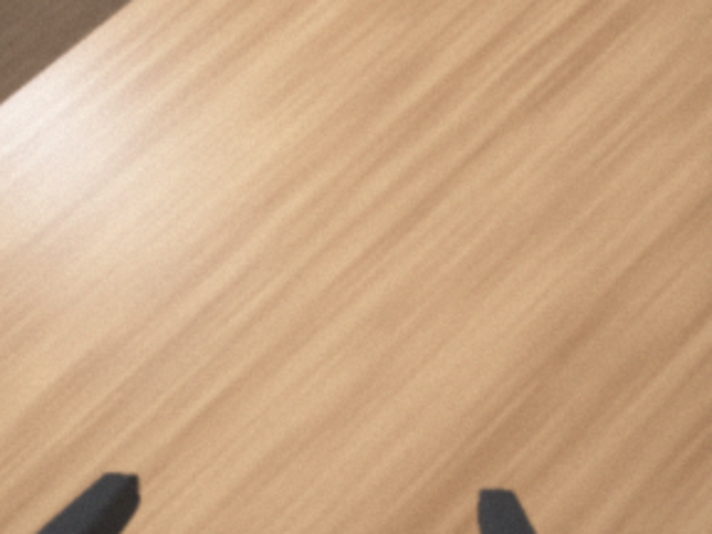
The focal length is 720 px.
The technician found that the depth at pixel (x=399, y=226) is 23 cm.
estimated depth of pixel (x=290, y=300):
22.7 cm
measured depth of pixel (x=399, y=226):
23 cm
